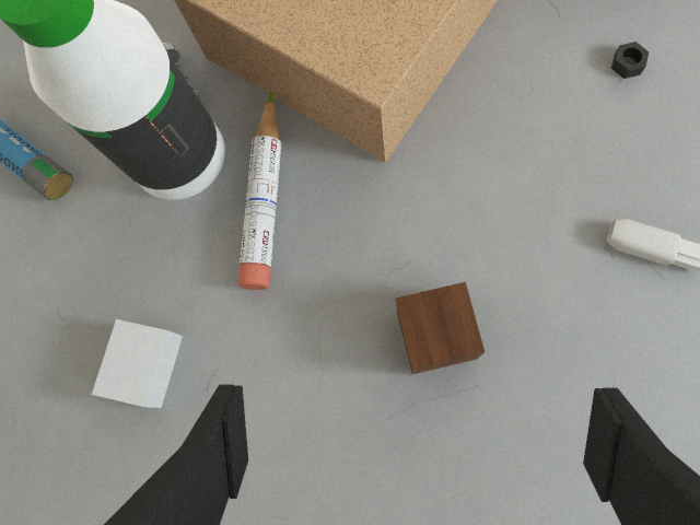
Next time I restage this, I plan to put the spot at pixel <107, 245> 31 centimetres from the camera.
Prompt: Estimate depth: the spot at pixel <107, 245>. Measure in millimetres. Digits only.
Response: 329

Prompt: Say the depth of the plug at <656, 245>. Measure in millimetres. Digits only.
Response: 289

